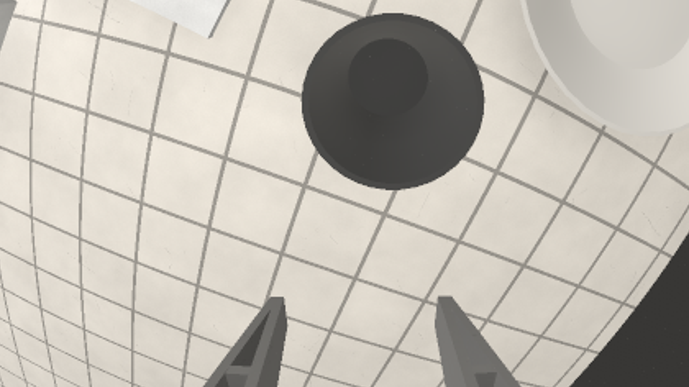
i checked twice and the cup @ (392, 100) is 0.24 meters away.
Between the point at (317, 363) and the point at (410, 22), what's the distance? 0.277 meters
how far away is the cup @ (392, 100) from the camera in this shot 0.24 meters
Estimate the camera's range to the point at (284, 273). 0.298 meters
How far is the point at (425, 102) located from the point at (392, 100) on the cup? 0.02 meters
